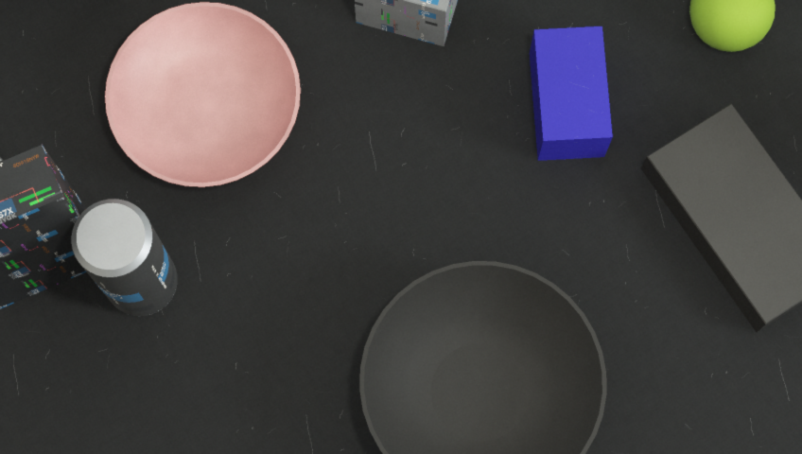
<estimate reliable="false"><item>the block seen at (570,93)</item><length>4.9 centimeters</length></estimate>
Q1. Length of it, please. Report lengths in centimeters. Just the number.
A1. 9.5

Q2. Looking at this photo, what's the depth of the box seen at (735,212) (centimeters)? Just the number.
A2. 118

